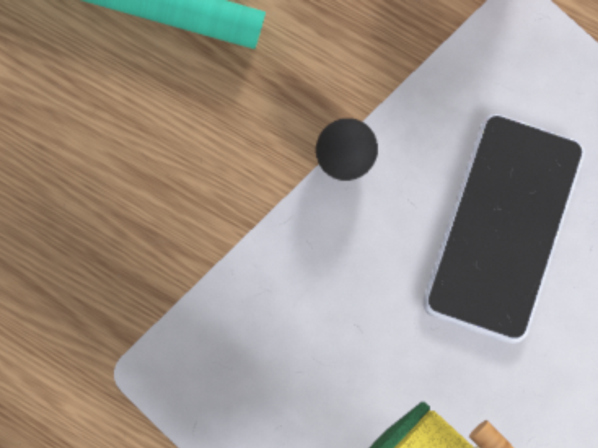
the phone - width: 7 centimeters.
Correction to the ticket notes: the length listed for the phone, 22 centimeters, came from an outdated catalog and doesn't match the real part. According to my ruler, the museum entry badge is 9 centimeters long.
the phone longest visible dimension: 14 centimeters.
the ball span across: 4 centimeters.
